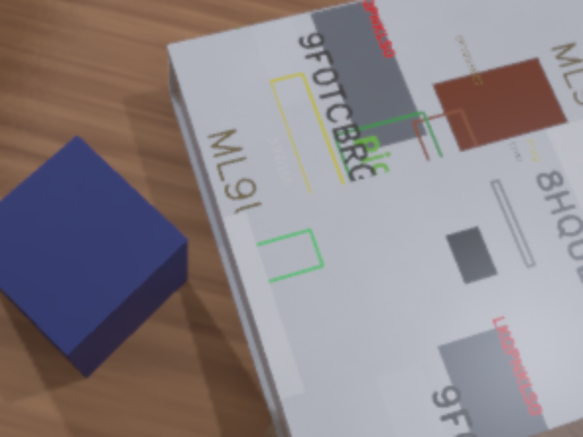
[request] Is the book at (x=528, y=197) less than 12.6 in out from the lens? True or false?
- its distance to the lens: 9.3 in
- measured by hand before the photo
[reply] true
